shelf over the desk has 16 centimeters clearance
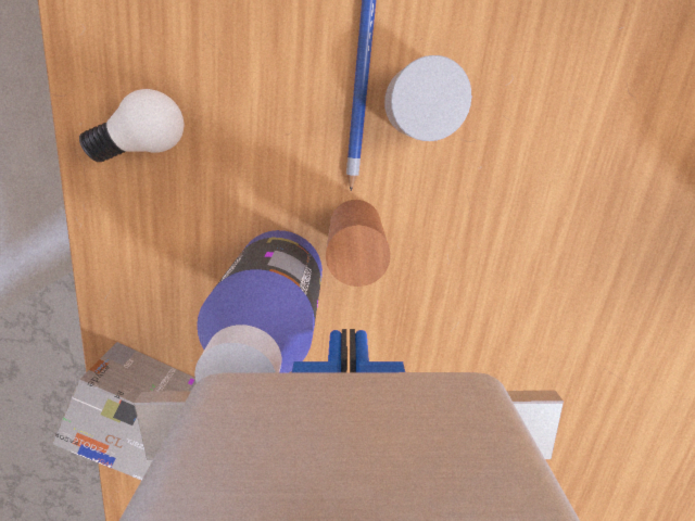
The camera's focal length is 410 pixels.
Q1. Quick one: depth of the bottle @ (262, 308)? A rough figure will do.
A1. 17 centimeters

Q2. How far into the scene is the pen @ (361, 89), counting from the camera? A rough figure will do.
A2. 21 centimeters

